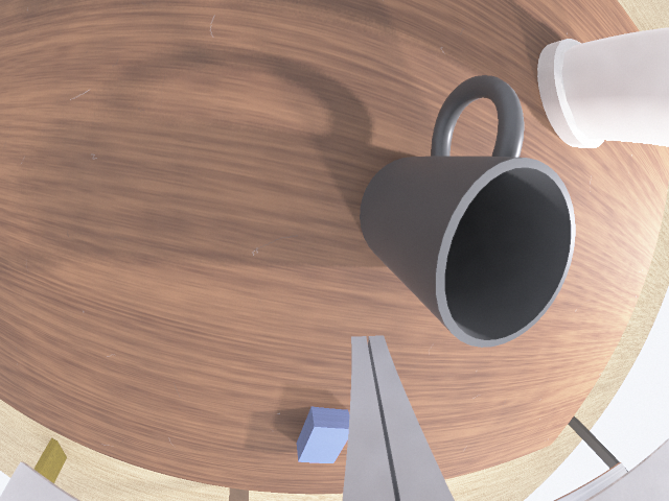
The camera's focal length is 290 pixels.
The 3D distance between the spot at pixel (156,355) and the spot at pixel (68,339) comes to 83 millimeters.
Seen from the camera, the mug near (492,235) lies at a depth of 134 millimeters.
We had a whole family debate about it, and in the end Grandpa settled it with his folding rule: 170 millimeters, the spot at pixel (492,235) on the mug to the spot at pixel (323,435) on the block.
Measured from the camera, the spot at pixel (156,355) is 159 millimeters away.
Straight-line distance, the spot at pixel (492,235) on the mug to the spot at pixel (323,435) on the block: 170 millimeters.
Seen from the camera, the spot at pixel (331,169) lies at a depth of 146 millimeters.
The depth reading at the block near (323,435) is 176 millimeters.
